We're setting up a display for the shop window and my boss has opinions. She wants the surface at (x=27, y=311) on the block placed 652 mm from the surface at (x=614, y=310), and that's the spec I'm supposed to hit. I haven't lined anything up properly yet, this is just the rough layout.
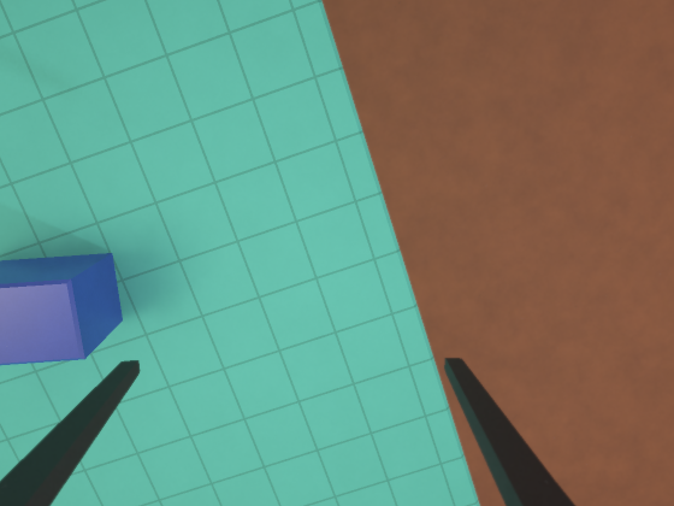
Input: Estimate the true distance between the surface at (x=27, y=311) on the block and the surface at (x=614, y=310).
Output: 1294 mm
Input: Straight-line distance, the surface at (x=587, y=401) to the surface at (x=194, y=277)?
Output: 1281 mm
